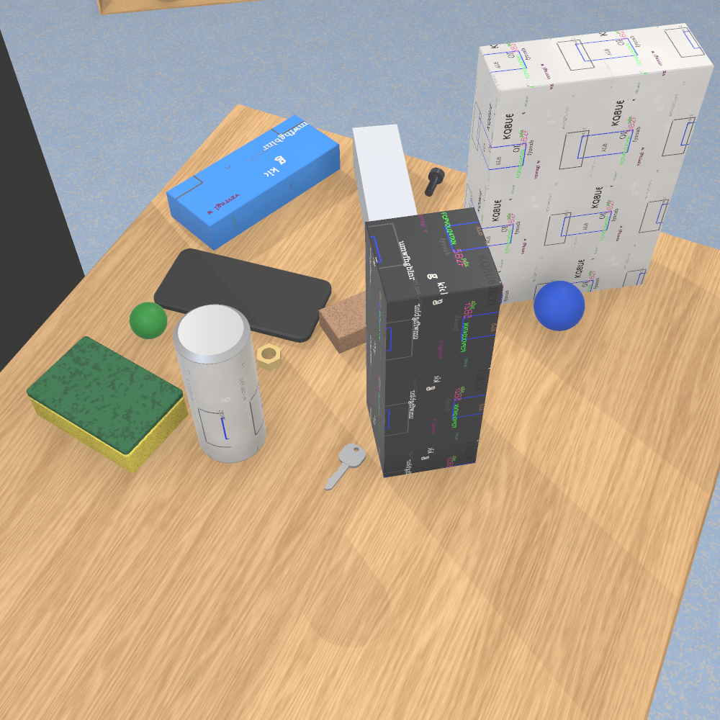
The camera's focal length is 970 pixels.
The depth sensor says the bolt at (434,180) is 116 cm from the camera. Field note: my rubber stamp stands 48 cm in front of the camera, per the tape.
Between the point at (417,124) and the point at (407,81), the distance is 22 cm.
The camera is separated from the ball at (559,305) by 99 cm.
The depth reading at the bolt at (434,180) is 116 cm.
